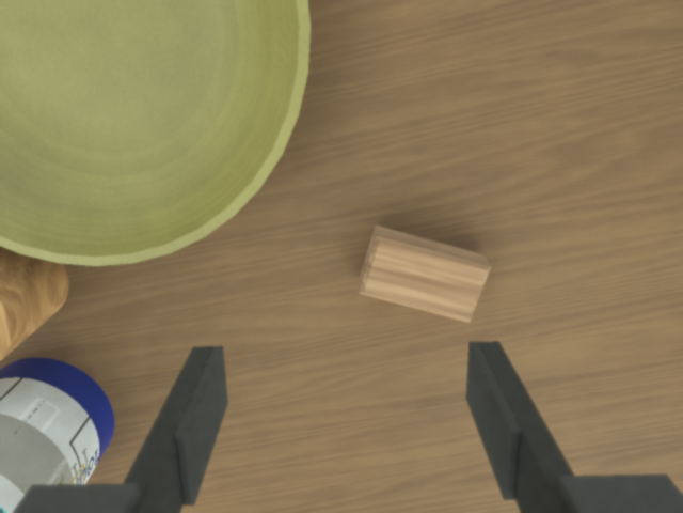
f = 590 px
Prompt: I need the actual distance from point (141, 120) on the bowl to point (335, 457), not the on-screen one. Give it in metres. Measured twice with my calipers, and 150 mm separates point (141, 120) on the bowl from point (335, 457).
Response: The stated value is 0.15 metres.

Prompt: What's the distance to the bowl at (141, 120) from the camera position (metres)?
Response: The camera is 0.196 metres from the bowl at (141, 120).

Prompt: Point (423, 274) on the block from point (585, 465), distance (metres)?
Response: 0.114 metres

